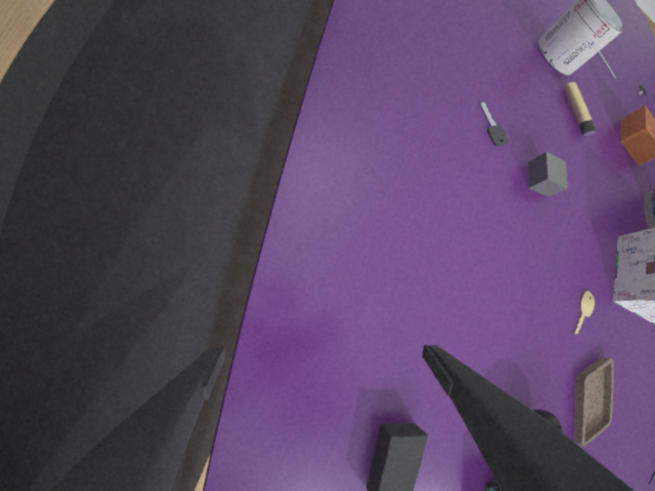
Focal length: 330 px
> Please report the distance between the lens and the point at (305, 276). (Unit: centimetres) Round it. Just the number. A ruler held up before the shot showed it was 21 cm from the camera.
21
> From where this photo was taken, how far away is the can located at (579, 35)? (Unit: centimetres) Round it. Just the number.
23
